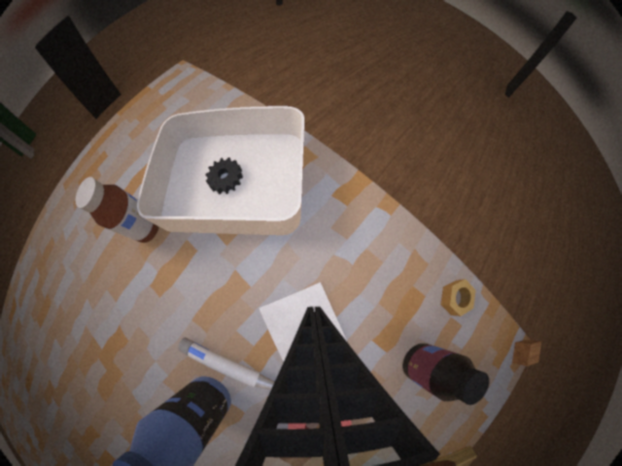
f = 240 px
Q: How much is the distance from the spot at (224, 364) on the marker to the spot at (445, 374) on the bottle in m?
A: The distance is about 0.208 meters.
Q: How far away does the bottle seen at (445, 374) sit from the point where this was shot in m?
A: 0.152 meters.
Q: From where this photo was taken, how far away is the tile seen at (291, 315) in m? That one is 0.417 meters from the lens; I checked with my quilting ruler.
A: According to the information above, 0.417 meters.
